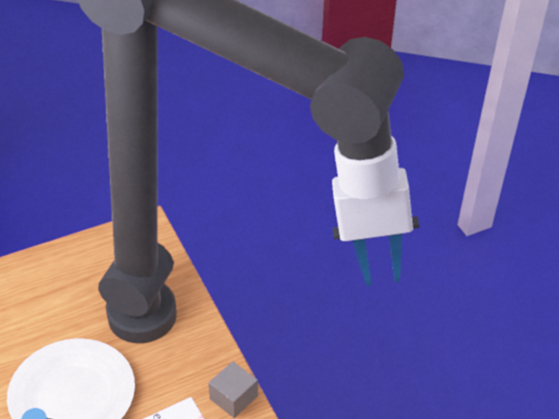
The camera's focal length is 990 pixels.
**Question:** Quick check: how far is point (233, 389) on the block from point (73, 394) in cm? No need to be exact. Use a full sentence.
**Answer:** Measured in 3D, the distance from point (233, 389) on the block to point (73, 394) is 23 cm.

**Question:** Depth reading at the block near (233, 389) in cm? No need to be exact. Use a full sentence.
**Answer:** Seen from the camera, the block near (233, 389) lies at a depth of 135 cm.

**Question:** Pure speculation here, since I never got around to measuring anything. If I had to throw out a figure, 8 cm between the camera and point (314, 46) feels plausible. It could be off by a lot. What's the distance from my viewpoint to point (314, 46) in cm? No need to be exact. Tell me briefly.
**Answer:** Along the camera's viewing axis, point (314, 46) is 103 cm out.

